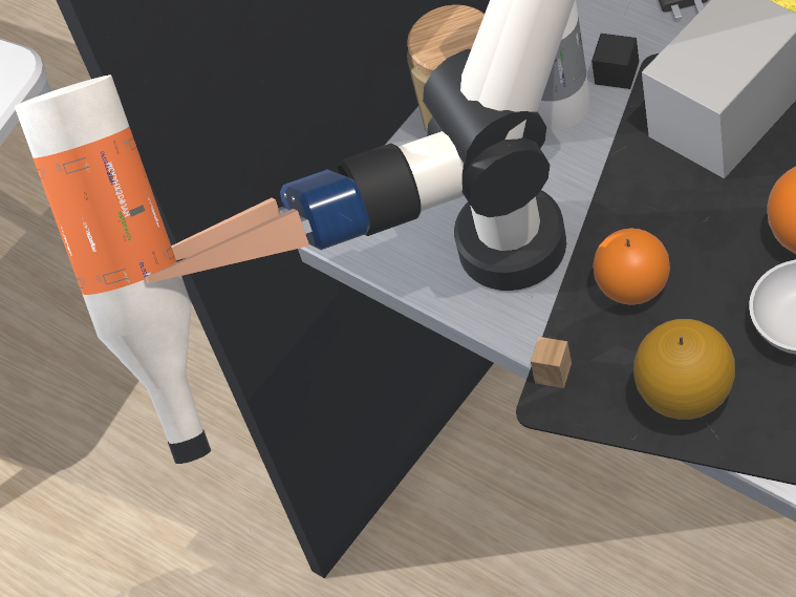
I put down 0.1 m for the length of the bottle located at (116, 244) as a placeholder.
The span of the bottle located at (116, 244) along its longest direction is 0.3 m.
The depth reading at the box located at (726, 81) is 1.77 m.
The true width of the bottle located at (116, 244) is 0.07 m.
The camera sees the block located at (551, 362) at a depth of 1.7 m.
